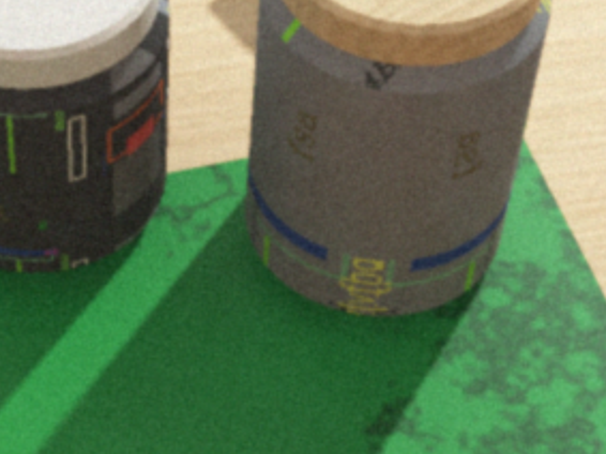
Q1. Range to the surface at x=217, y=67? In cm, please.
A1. 67.3 centimetres.

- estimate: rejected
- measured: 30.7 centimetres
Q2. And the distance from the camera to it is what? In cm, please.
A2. It's 30.7 centimetres.

